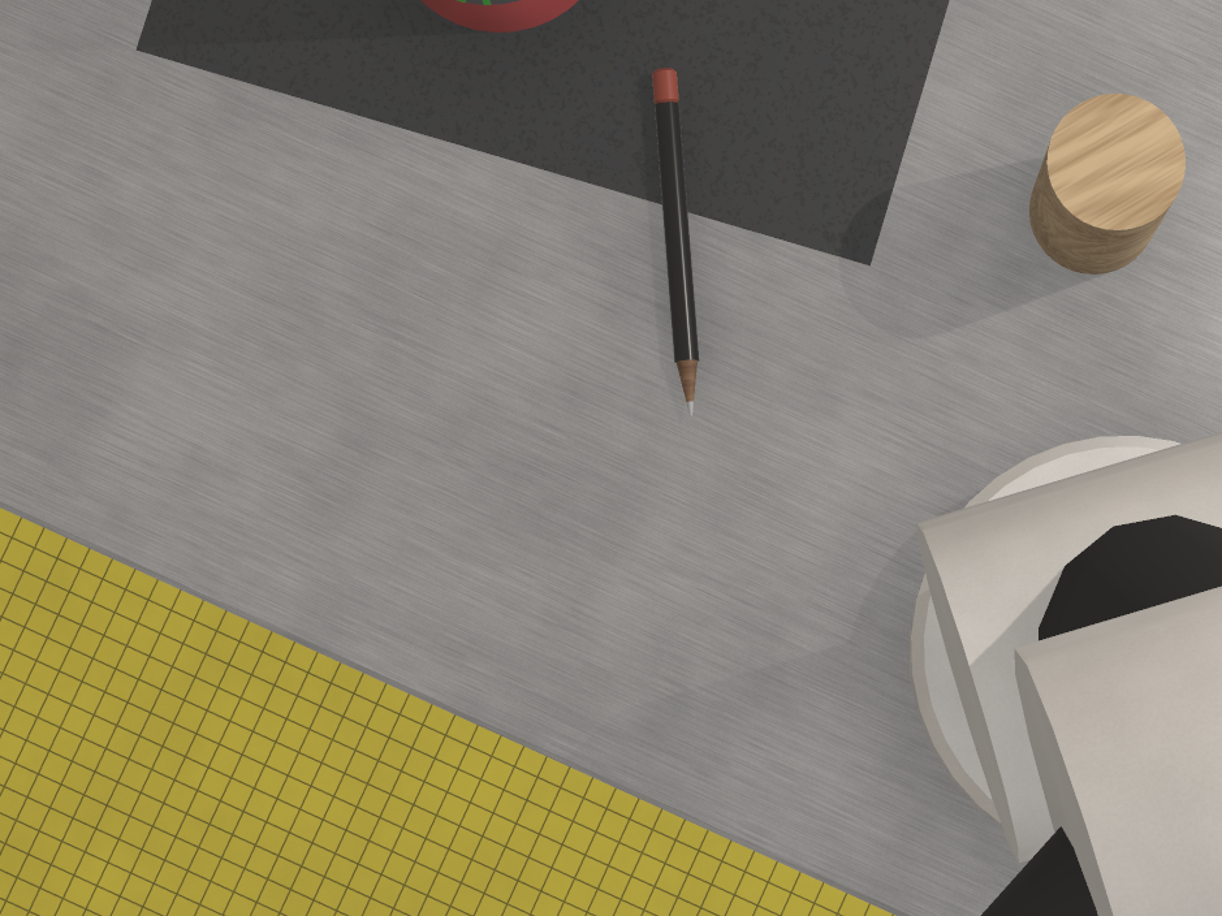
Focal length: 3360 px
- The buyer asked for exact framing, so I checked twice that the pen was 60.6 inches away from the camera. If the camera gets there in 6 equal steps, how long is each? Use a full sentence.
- That comes to 10.1 inches.
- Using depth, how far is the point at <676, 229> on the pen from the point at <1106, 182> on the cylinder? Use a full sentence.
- The 3D distance between the point at <676, 229> on the pen and the point at <1106, 182> on the cylinder comes to 8.6 inches.
